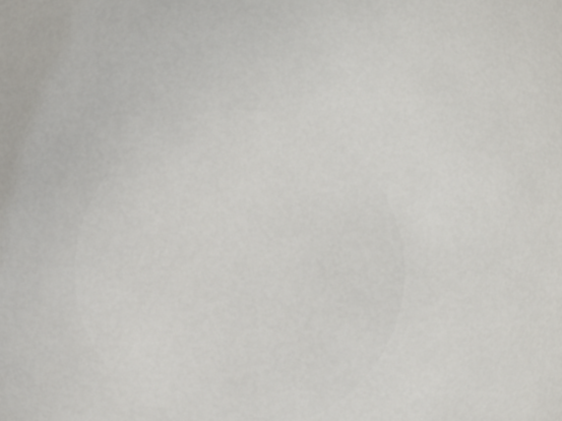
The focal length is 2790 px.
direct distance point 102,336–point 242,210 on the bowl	0.029 metres
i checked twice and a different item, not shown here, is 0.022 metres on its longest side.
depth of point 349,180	0.434 metres
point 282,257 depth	0.431 metres
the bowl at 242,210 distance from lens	0.432 metres
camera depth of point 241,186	0.433 metres
